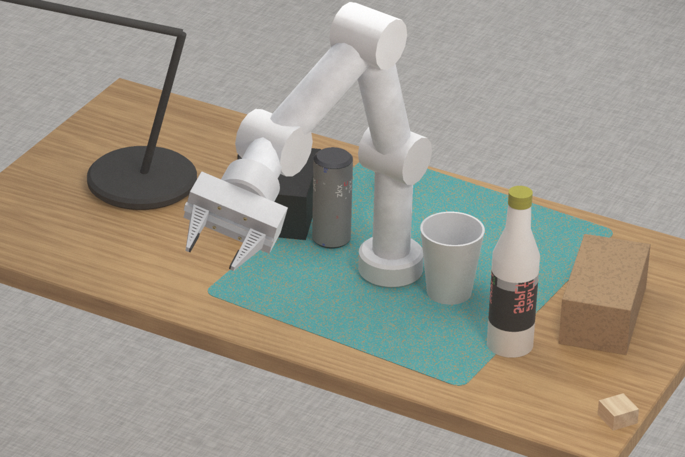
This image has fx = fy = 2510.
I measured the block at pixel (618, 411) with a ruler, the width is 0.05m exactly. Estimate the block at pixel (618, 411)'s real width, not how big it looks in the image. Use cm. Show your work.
Actual size ≈ 5.0 cm (your figure)
There's nothing to calculate: the width is 5.0 cm.
